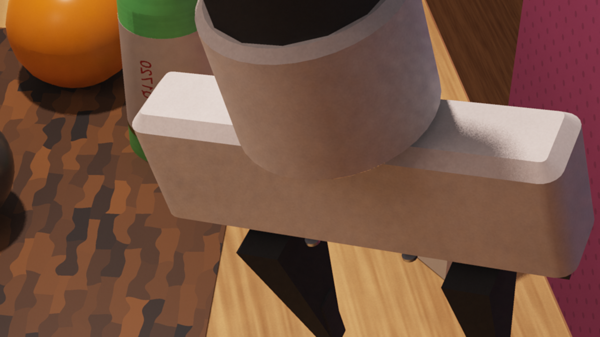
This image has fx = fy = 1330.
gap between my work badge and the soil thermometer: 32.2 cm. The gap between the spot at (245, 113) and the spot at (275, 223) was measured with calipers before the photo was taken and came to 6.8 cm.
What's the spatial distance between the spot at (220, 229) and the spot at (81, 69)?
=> I get 14.1 cm.
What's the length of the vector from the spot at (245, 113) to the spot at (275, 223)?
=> The answer is 6.8 cm.
